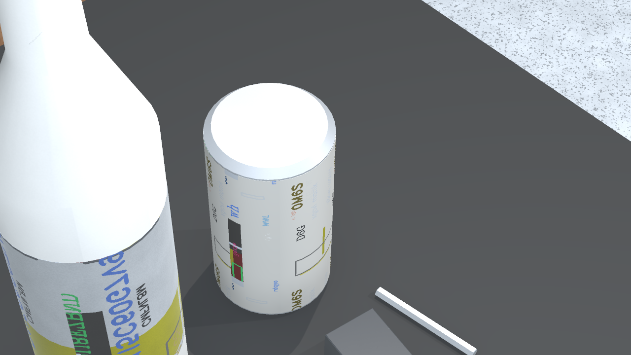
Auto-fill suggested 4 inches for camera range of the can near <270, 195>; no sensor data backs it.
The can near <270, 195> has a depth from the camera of 22.5 inches.
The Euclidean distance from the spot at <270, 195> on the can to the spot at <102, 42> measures 10.8 inches.
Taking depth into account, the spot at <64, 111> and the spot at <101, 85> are 0.7 inches apart.
